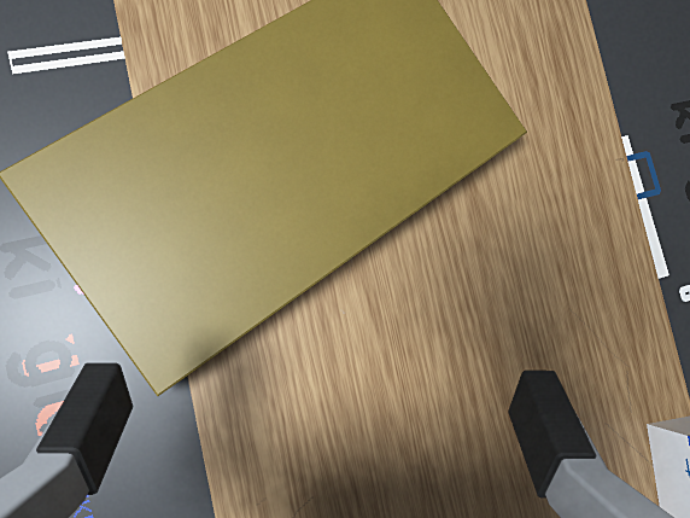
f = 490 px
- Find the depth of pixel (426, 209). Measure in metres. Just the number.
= 0.241
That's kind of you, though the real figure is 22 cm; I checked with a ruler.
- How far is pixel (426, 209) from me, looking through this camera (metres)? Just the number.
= 0.22
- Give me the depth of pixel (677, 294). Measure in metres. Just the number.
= 0.243
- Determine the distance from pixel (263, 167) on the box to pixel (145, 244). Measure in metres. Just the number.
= 0.052
